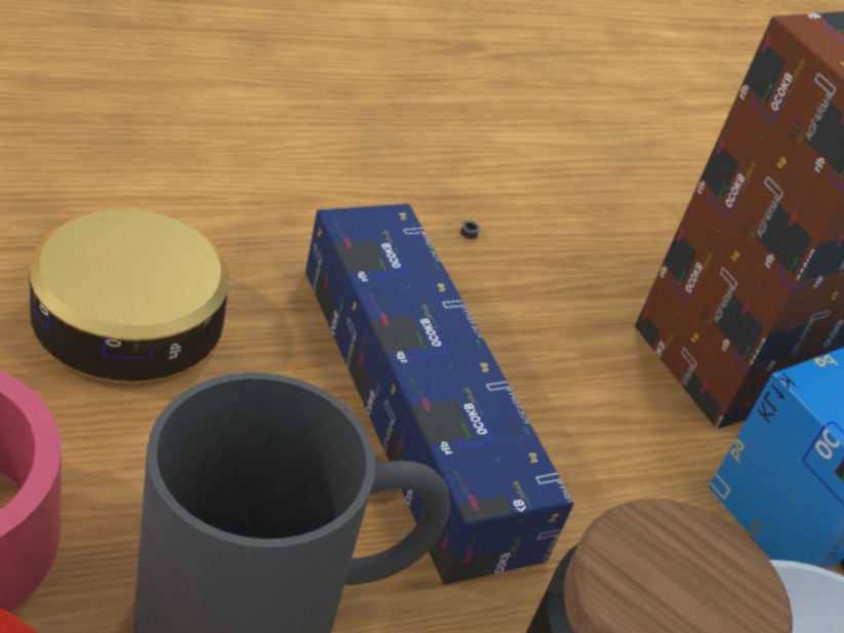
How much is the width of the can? 82 mm
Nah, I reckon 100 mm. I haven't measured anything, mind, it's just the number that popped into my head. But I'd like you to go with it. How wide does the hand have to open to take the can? 82 mm
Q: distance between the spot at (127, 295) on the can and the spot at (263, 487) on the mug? 118 mm
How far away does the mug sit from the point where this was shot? 459 mm
